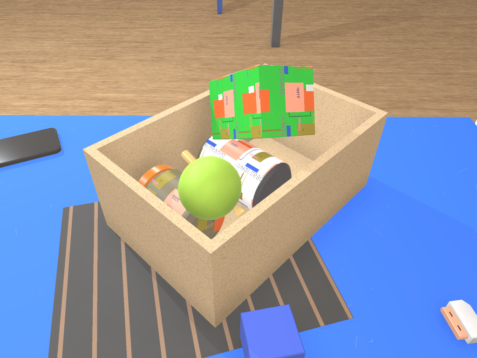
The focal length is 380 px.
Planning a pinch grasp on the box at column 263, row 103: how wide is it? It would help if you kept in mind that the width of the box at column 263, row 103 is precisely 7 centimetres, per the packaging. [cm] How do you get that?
Physical span = 7.0 cm (your figure)
There's nothing to calculate: the width is 7.0 cm.
